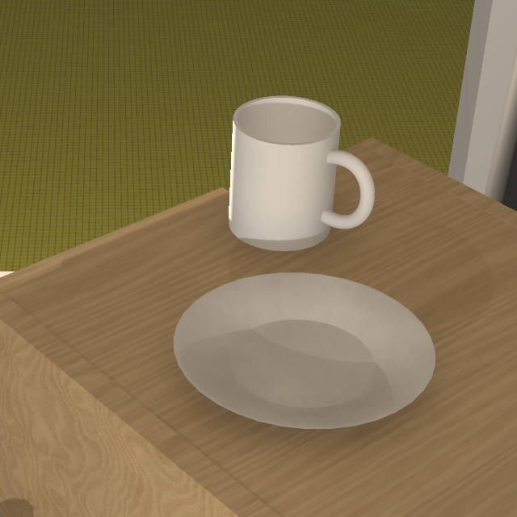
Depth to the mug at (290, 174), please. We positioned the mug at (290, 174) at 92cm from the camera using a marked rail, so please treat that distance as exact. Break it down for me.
Depth = 92.0 cm (your figure)
There's nothing to calculate: the depth is 92.0 cm.
